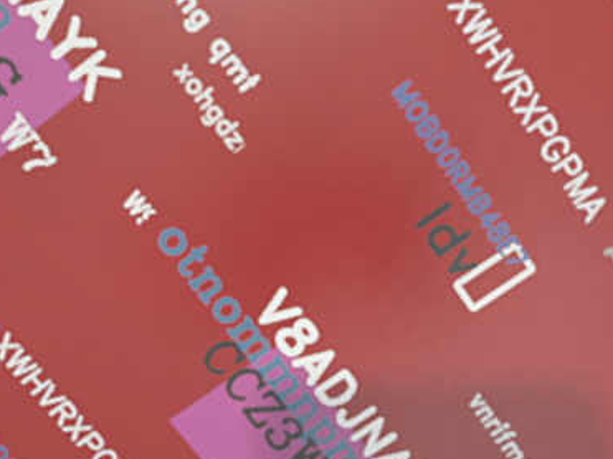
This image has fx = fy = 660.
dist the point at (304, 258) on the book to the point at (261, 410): 3.4cm
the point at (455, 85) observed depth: 12.4cm
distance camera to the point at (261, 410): 13.7cm
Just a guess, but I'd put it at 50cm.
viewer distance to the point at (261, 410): 13.7cm
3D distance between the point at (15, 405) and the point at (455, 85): 11cm
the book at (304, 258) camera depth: 13.1cm
